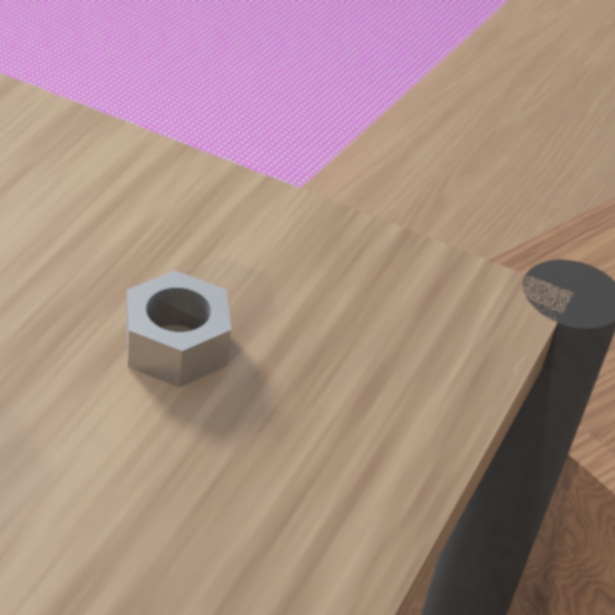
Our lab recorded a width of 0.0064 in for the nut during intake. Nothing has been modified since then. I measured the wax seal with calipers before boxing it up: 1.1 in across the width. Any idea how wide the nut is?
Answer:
Roughly 0.8 in. The 0.0064 in figure must have the wrong number or unit.
